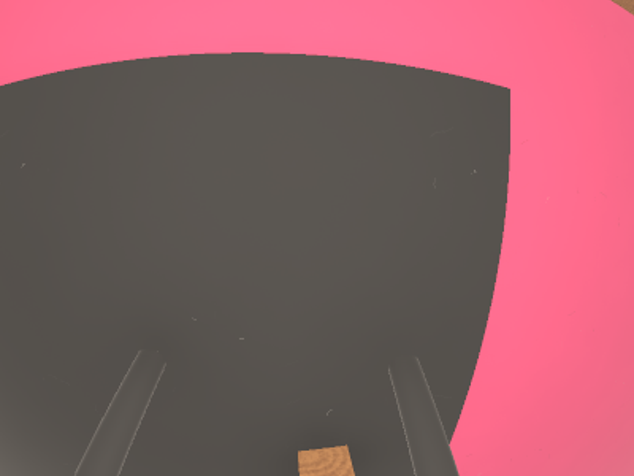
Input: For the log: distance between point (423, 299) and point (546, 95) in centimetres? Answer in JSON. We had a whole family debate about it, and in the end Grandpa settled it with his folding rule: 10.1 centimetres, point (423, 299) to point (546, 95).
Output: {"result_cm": 10.1}
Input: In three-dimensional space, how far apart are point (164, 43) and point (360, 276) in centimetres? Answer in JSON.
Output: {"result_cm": 10.6}
